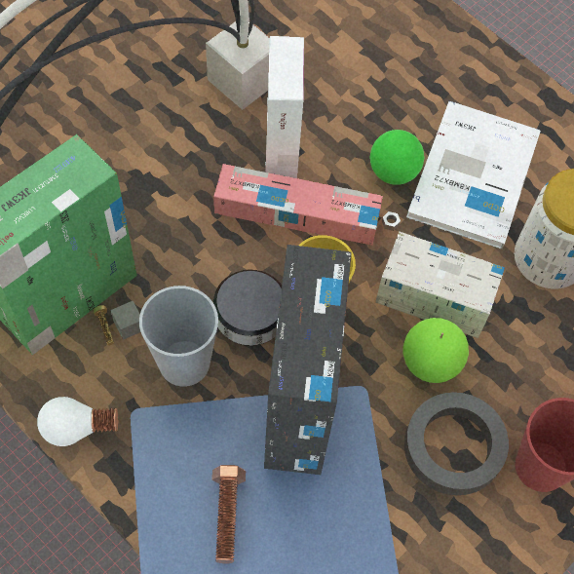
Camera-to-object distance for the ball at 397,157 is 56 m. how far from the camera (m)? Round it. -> Roughly 1.25 m. The 56 m figure must have the wrong number or unit.
